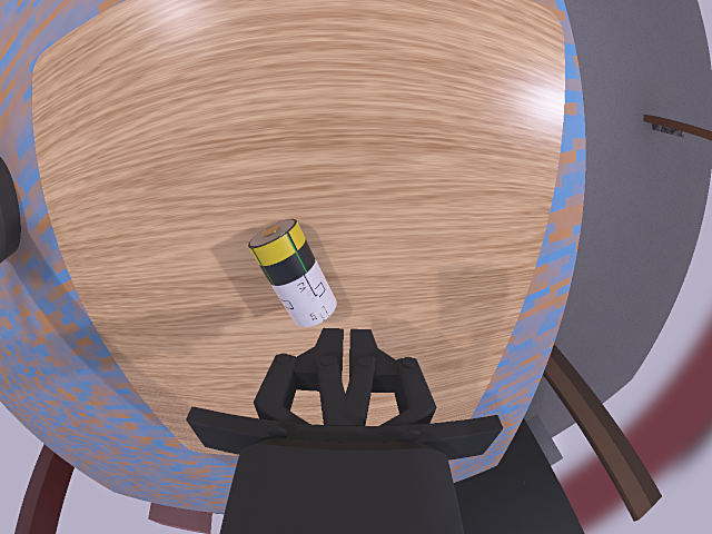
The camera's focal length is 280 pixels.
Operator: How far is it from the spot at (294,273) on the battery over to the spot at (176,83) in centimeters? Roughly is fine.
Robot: 11
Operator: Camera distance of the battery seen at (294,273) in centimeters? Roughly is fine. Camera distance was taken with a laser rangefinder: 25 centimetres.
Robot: 25
